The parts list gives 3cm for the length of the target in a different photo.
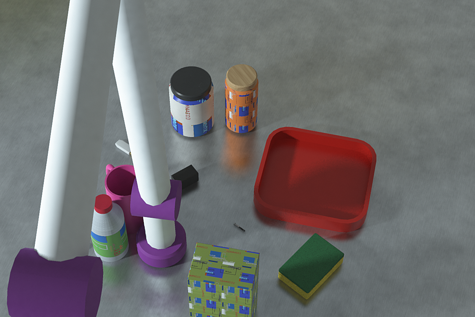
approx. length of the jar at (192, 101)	13cm.
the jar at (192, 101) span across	8cm.
